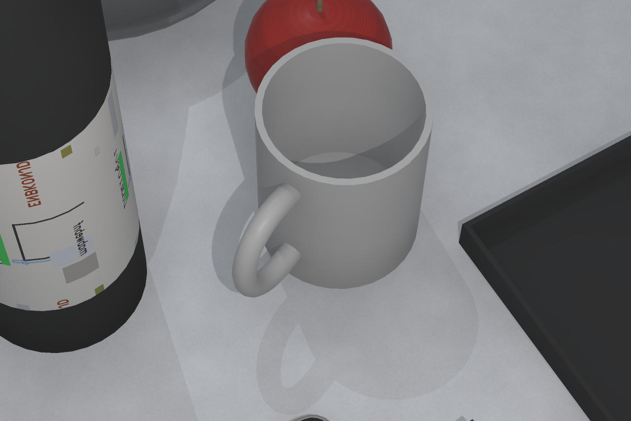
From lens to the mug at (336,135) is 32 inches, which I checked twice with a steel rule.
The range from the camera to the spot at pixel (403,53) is 34 inches.
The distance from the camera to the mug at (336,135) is 32 inches.
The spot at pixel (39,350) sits 30 inches from the camera.
